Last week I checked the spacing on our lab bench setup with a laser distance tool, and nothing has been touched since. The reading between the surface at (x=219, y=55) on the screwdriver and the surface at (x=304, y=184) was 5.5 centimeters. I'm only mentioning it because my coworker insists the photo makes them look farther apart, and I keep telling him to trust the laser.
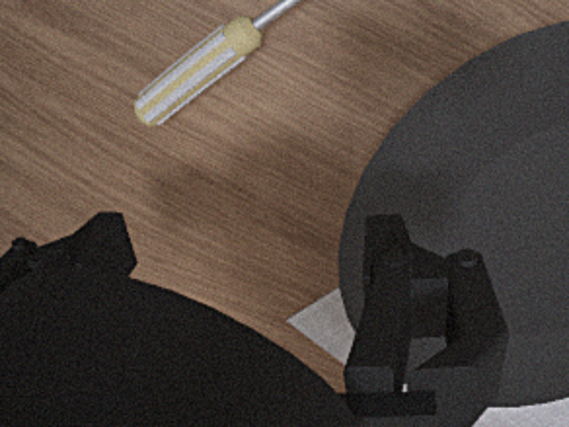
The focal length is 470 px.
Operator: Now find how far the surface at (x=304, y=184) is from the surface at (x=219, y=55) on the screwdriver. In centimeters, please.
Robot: 5.5 centimeters
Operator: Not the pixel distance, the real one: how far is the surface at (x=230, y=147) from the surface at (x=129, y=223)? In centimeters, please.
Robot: About 5.8 centimeters
